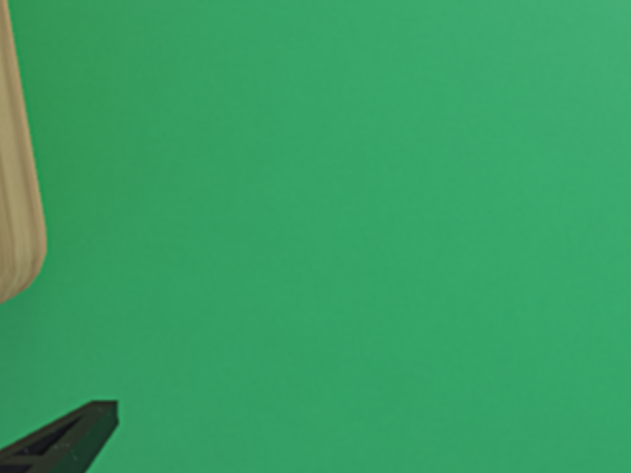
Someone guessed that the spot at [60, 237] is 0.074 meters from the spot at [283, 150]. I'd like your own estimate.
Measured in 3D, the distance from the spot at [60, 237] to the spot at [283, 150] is 0.056 meters.
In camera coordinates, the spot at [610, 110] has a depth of 0.201 meters.
